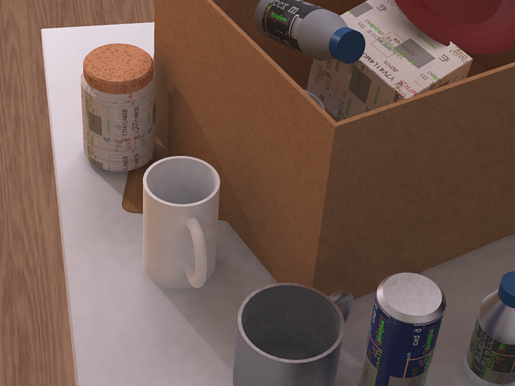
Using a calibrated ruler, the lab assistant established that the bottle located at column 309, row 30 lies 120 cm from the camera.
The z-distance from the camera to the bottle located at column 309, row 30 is 120 cm.
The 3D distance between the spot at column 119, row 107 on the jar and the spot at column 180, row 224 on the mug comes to 19.7 cm.
